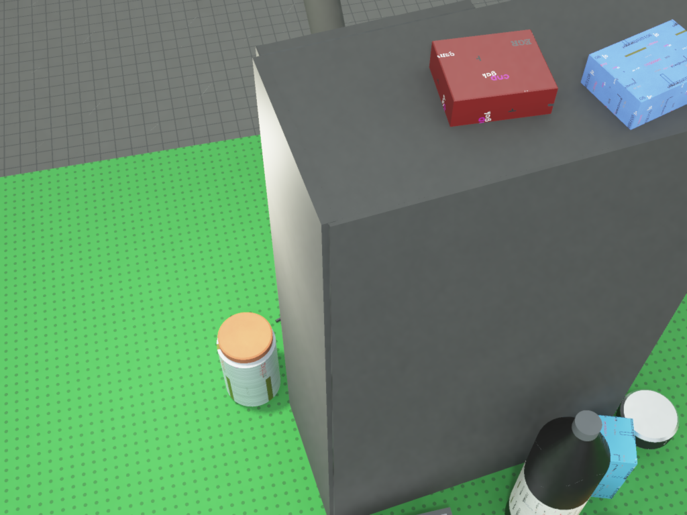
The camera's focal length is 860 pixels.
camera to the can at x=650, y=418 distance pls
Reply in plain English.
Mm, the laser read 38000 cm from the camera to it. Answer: I think there's been a mix-up: it looks like 125 cm, not 38000 cm.
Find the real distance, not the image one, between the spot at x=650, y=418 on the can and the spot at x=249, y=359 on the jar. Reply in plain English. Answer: approx 59 cm
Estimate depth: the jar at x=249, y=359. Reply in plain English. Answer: About 118 cm.
